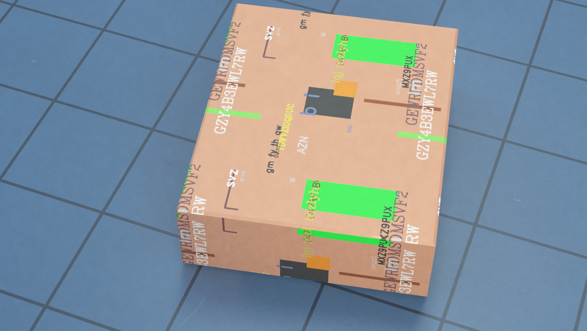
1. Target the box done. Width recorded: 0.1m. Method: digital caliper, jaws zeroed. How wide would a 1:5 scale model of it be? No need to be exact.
0.02m
